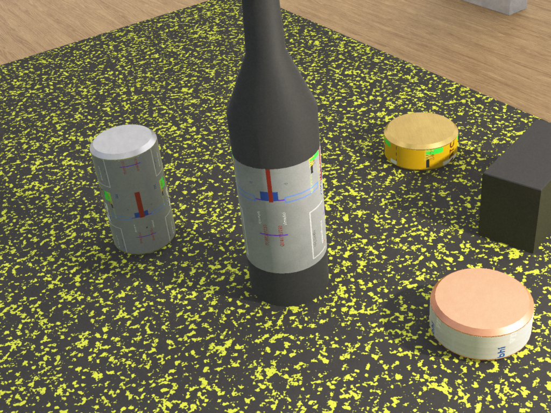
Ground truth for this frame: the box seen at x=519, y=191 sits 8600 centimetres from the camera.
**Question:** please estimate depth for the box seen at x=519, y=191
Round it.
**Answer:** That 8600 centimetres doesn't fit this picture. I'd estimate 71 centimetres.

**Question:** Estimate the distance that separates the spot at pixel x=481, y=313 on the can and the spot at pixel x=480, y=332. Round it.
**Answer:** 2 centimetres

